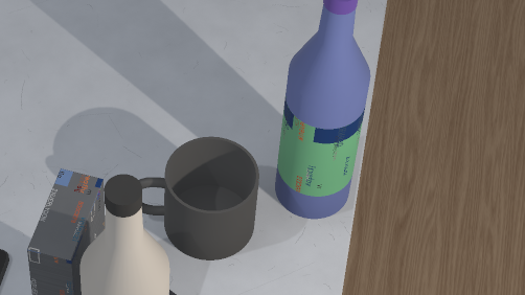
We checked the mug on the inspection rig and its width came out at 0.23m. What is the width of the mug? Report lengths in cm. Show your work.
True size = 23.0 cm, as given
No estimate is needed, so the answer is 23.0 cm.
